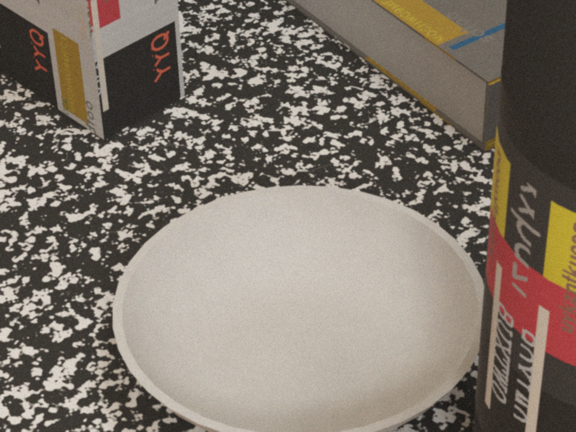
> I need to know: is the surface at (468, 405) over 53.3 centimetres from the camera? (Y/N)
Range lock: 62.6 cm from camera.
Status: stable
Y
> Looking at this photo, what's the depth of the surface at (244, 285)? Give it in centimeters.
67.1
